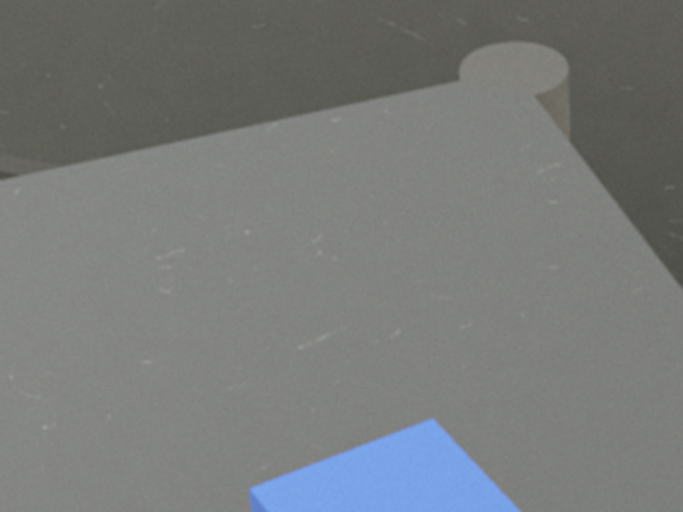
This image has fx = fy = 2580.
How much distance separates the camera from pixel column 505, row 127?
47.1 cm.
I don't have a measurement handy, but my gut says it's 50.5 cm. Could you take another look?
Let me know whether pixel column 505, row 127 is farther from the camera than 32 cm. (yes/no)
Yes.
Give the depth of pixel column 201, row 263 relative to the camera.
44.1 cm.
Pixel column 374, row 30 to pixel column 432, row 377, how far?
51.1 cm.
